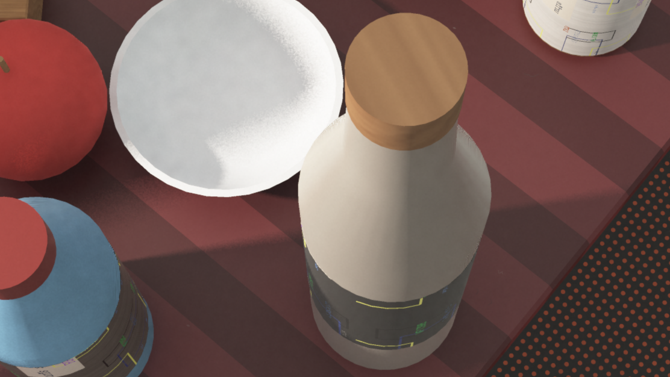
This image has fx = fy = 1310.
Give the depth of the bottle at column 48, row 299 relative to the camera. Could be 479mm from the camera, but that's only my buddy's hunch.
423mm
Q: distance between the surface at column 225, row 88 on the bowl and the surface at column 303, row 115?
37mm
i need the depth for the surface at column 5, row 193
554mm
